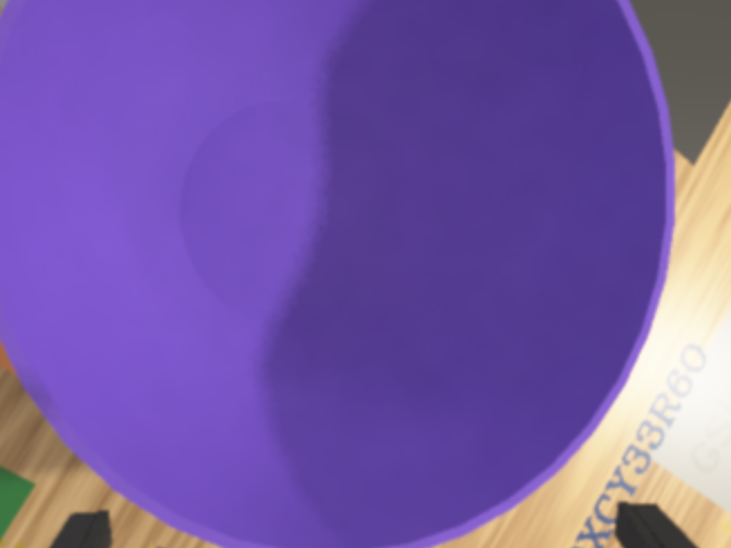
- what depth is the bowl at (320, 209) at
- ~259 mm.
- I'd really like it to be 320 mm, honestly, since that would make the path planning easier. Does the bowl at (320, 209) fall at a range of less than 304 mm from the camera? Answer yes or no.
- Yes.
